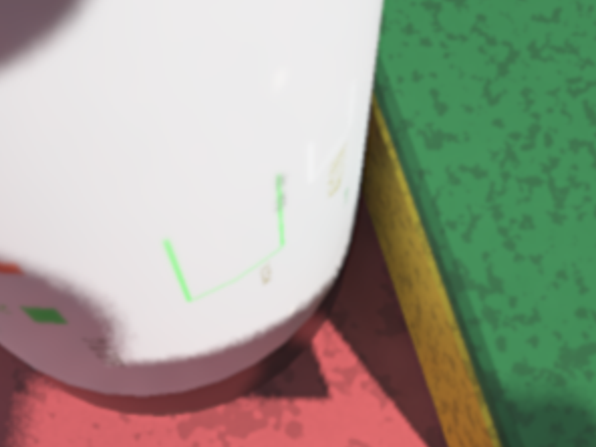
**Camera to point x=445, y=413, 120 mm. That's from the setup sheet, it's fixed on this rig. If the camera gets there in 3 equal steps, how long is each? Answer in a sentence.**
It works out to 40 mm.

